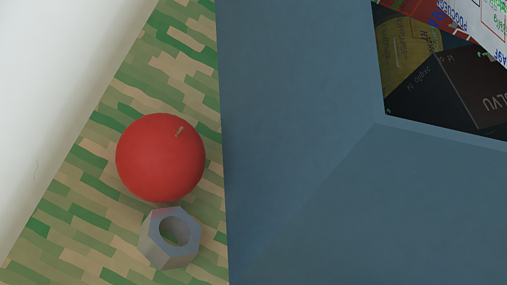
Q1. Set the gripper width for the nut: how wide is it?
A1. roughly 4cm

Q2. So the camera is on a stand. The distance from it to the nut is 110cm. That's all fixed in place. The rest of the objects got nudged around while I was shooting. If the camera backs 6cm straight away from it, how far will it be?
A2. 116cm

